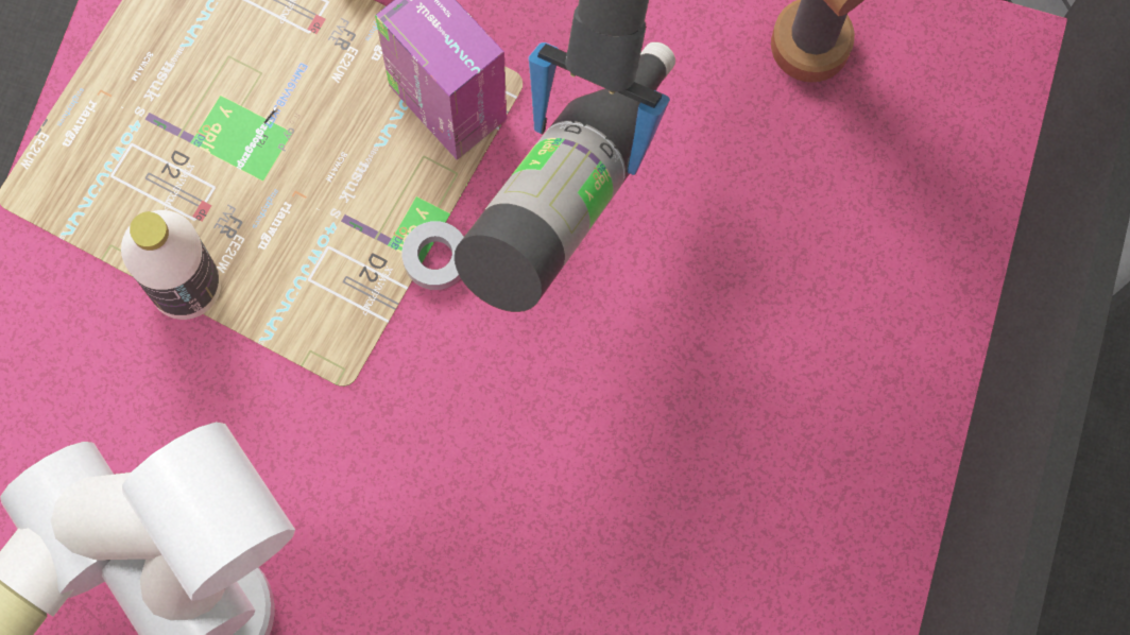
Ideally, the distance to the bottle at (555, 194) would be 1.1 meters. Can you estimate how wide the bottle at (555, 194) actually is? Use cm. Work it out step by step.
Distance ≈ 153.8 cm
Opposite edges: (516, 169), (593, 224)
Size in the image = √((593 − 516)² + (224 − 169)²) = 95 px
Focal length ≈ 1960 px
True size = distance × size in the image / focal length = 153.8 × 95 / 1960 = 7.5 cm
